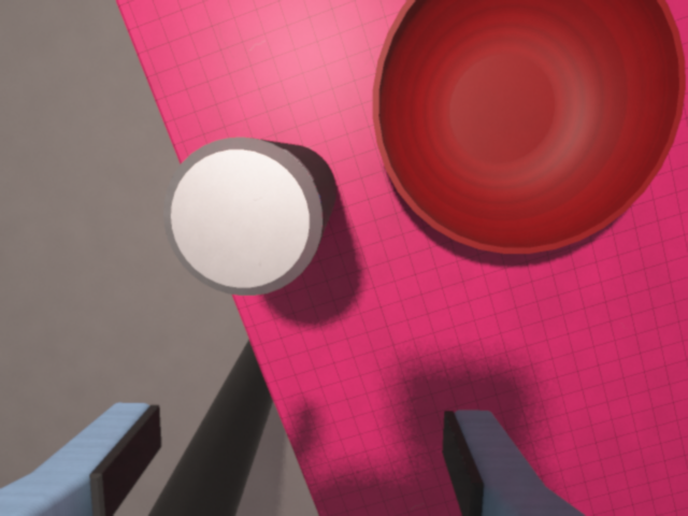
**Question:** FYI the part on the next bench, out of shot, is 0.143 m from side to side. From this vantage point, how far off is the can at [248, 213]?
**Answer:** The camera is 0.159 m from the can at [248, 213].

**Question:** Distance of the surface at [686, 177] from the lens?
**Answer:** Approximately 0.284 m.

